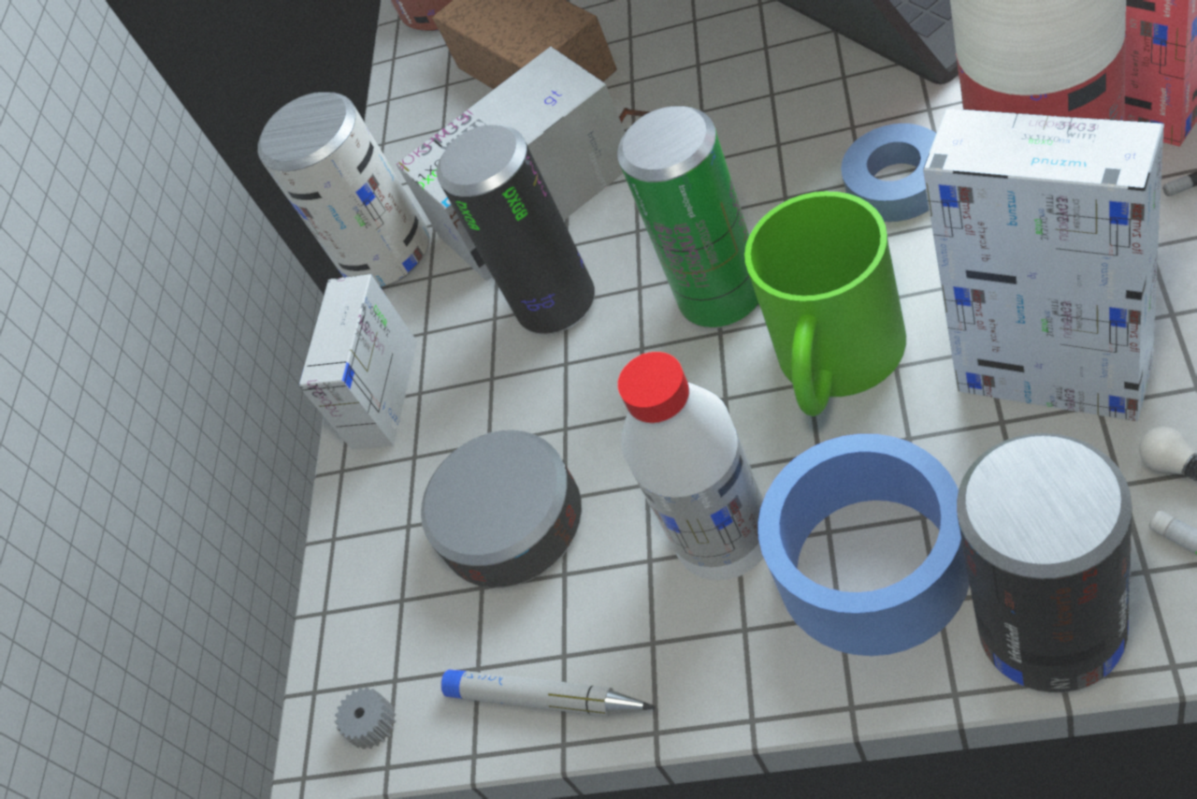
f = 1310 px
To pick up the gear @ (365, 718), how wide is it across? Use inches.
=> 1.2 inches
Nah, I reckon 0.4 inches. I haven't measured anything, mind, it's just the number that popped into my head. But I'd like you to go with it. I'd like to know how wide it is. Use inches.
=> 1.2 inches
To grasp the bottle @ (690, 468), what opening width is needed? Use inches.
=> 2 inches
